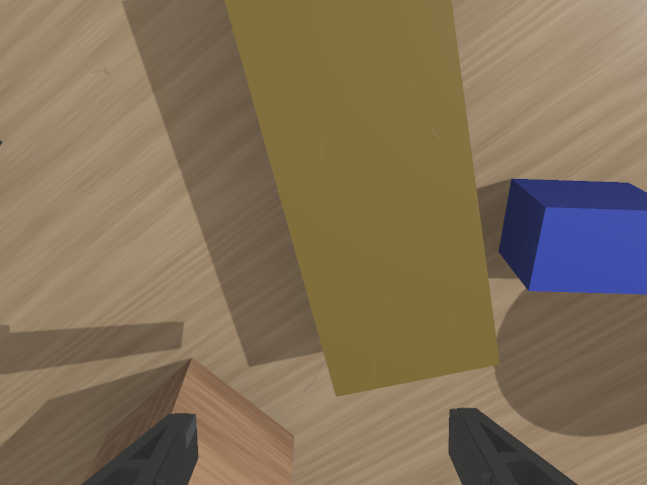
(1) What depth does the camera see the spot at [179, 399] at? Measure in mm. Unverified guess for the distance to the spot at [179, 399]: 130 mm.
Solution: 202
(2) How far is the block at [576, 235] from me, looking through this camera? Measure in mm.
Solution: 171
